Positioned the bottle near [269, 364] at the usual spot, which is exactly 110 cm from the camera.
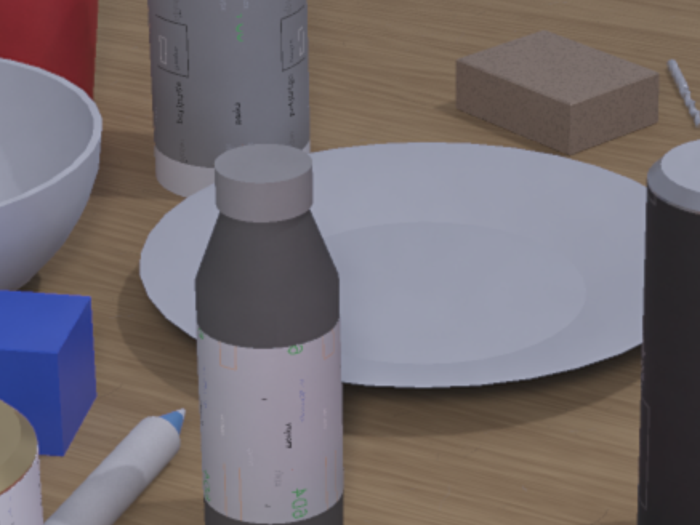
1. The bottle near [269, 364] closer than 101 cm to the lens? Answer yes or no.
No.
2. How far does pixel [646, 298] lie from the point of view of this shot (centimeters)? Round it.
109 cm.
